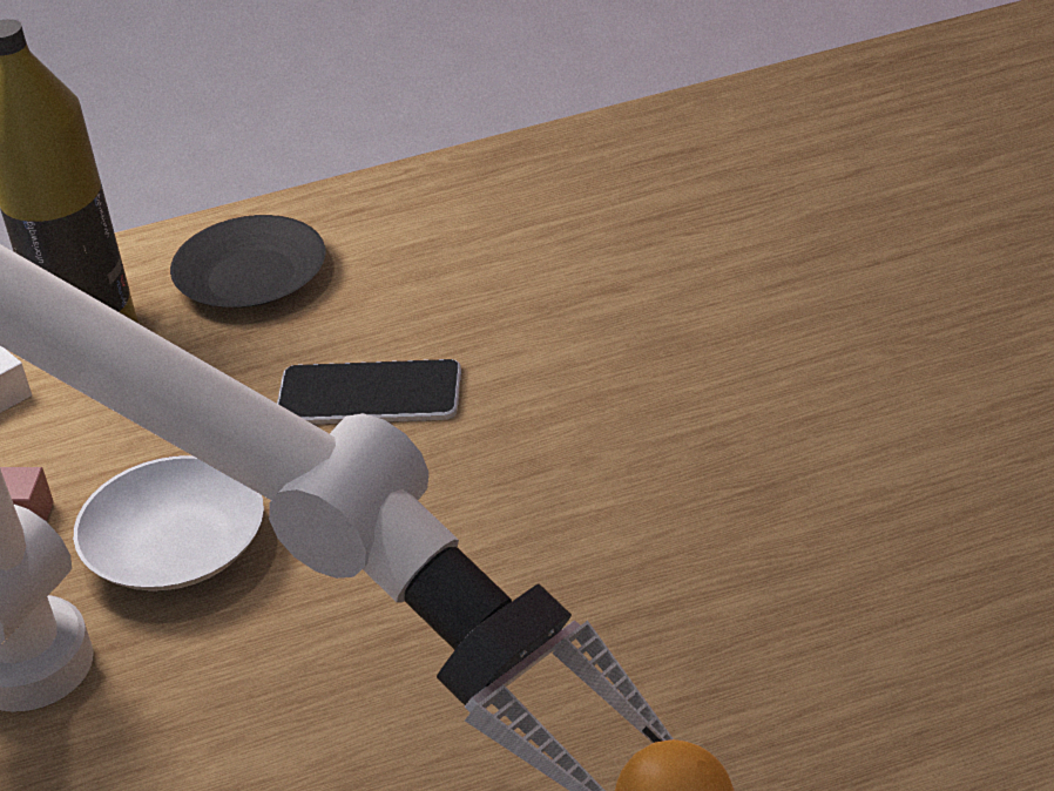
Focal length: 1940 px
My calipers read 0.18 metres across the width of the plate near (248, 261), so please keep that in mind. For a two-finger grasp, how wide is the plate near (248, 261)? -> 0.18 metres.
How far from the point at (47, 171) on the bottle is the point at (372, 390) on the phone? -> Approximately 0.41 metres.
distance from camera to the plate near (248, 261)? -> Approximately 2.3 metres.
